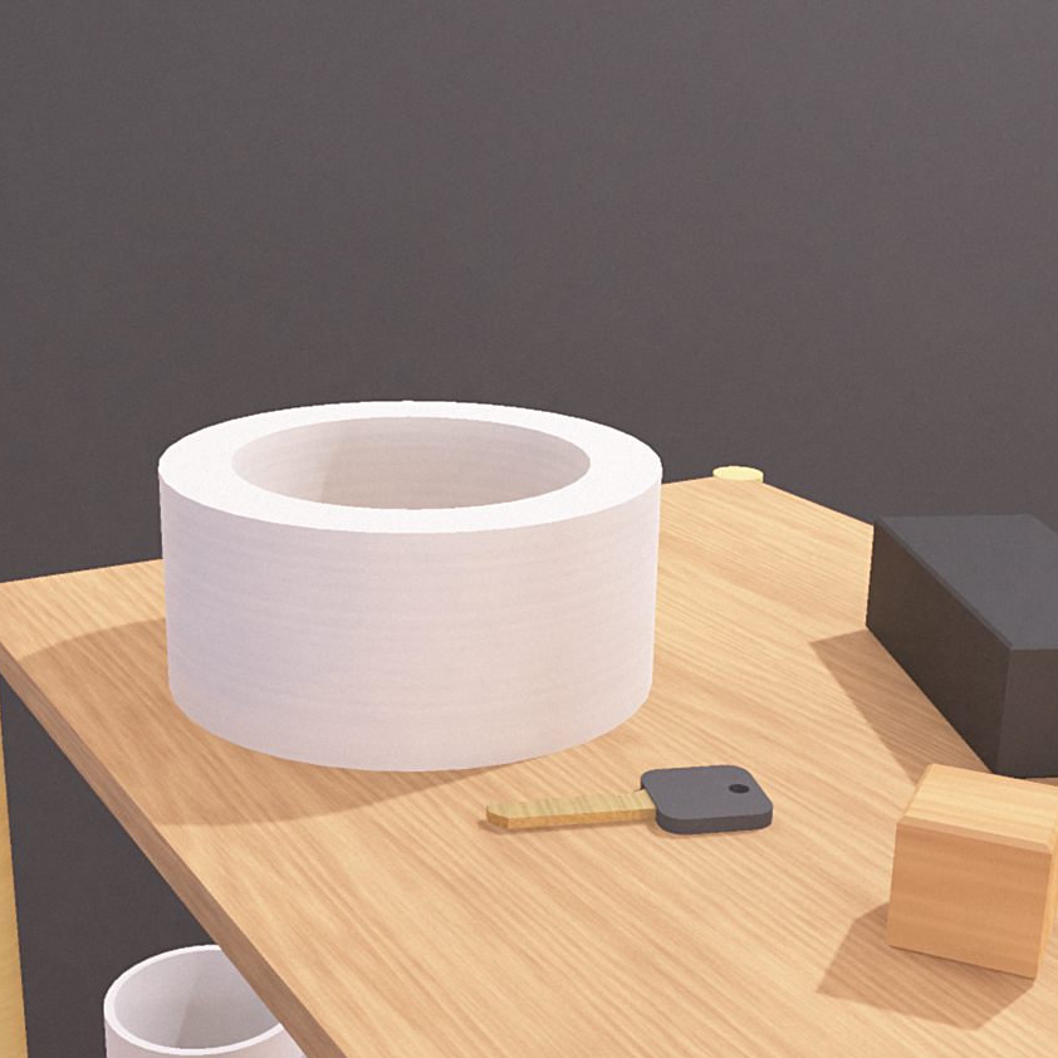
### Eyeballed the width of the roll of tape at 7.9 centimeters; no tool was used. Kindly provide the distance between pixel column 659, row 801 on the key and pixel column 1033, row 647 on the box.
around 7.7 centimeters

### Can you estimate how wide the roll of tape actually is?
around 10 centimeters

